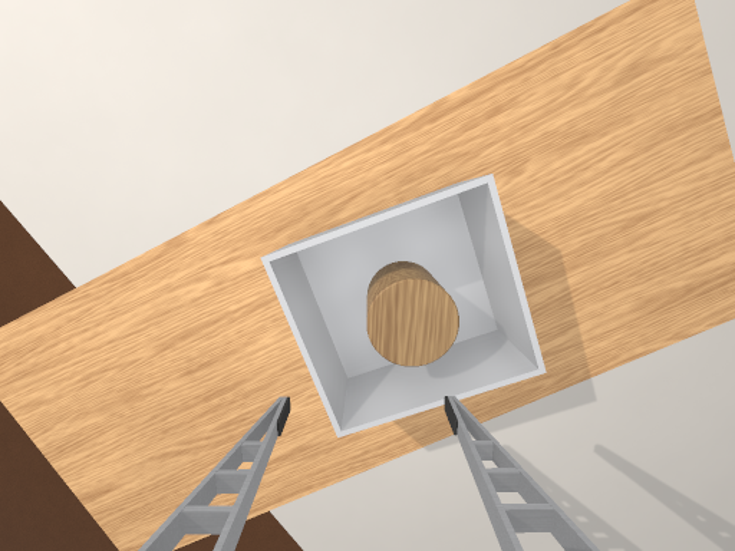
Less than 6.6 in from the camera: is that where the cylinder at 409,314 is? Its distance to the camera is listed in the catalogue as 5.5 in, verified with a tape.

Yes.

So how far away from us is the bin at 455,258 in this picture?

The camera is 7.2 in from the bin at 455,258.

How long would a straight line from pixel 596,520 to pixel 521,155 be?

I get 9.5 in.

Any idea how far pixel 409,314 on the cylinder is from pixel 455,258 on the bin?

Straight line: 2.3 in.

